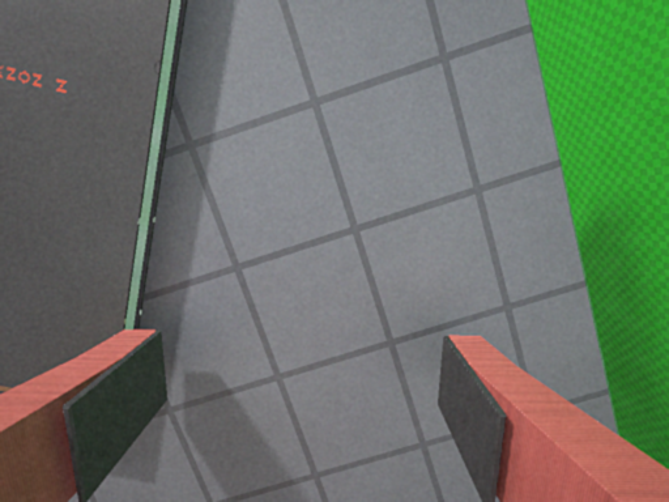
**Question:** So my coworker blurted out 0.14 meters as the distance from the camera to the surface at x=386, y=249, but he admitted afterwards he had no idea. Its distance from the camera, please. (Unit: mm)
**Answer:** Around 108mm.

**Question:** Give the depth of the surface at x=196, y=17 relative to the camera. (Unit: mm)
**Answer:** Around 97mm.

